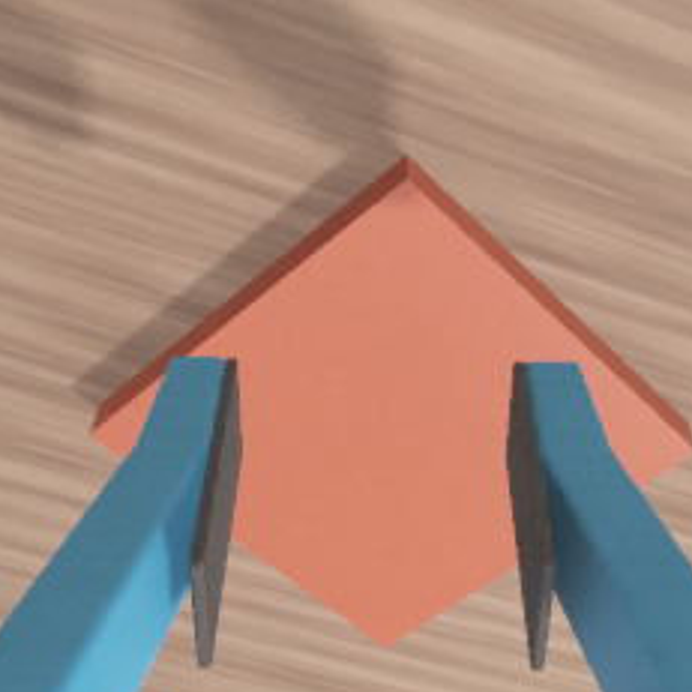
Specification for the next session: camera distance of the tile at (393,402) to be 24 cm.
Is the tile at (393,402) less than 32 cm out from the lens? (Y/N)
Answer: Y
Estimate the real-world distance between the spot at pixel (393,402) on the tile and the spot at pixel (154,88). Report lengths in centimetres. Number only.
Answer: 7
